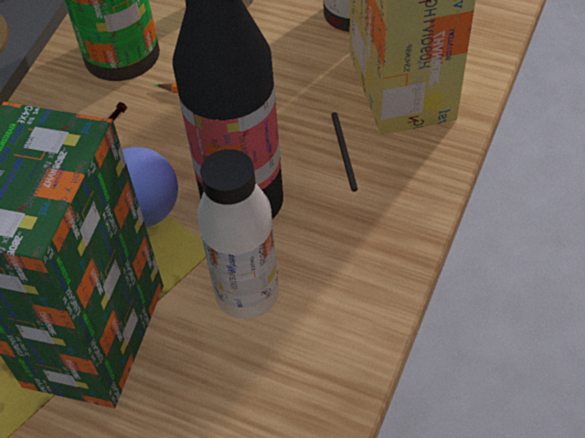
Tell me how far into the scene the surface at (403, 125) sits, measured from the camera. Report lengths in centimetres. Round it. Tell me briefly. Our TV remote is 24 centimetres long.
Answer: About 66 centimetres from the camera.
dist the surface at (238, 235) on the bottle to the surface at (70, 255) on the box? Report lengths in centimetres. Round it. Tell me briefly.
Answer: Roughly 10 centimetres.
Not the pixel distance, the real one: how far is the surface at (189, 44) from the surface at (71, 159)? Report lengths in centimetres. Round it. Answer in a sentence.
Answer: My estimate is 10 centimetres.
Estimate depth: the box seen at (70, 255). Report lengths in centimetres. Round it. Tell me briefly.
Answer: 44 centimetres or so.
